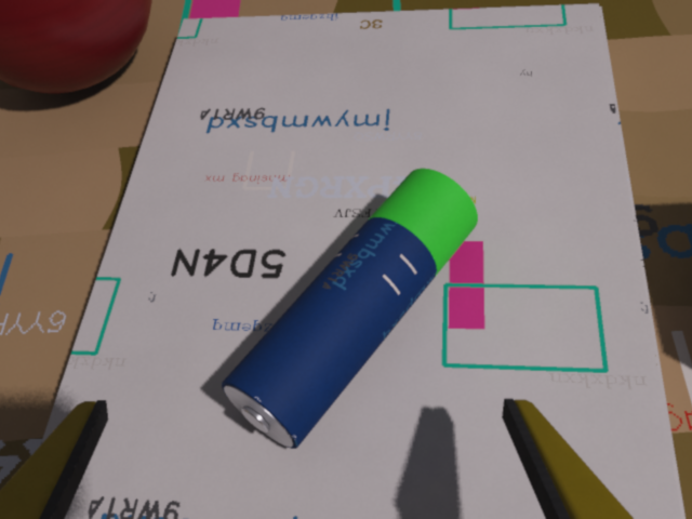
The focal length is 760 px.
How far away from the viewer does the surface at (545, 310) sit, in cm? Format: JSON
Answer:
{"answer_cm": 17.9}
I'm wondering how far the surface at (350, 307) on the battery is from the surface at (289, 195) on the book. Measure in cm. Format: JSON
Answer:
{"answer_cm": 5.7}
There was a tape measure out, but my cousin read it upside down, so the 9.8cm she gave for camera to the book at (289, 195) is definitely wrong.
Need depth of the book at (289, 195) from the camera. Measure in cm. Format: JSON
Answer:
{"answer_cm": 20.8}
